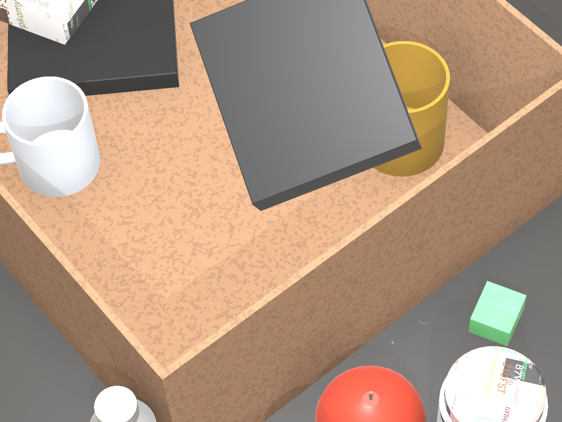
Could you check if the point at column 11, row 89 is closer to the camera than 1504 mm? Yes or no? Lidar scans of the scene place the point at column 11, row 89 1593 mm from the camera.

no

